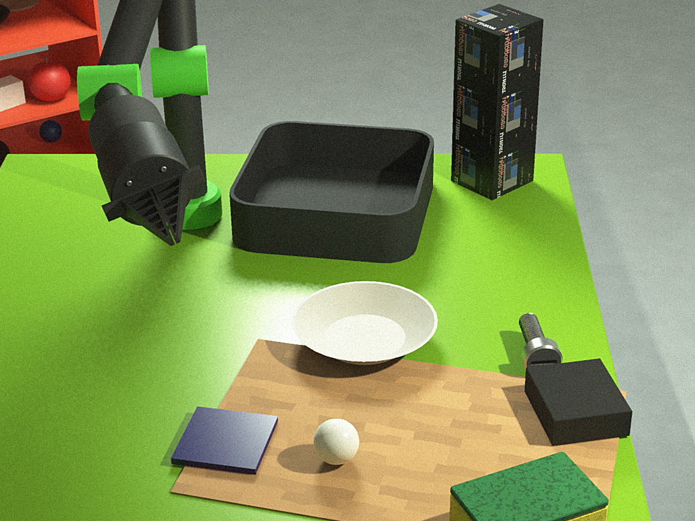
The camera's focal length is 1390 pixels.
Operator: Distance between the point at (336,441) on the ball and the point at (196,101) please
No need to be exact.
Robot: ~0.5 m
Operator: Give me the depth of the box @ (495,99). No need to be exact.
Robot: ~1.6 m
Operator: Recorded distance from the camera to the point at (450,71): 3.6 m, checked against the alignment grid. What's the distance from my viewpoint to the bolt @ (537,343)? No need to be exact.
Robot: ~1.3 m
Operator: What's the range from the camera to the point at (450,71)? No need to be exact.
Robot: 3.6 m
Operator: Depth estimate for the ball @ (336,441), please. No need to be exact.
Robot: ~1.2 m
